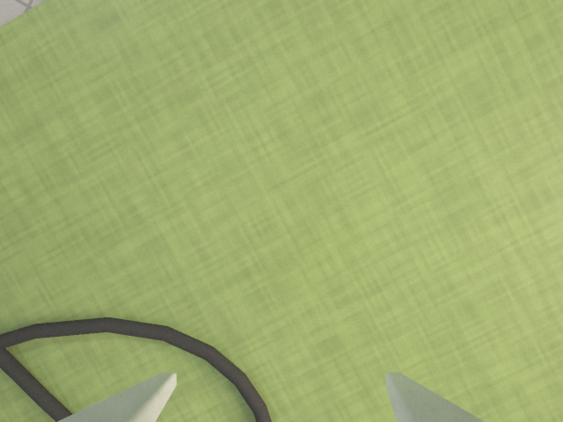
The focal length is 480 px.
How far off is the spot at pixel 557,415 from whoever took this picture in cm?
17.1
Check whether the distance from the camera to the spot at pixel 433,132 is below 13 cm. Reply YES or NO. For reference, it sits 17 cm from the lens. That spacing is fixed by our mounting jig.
NO
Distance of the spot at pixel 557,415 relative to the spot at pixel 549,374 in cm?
1.6
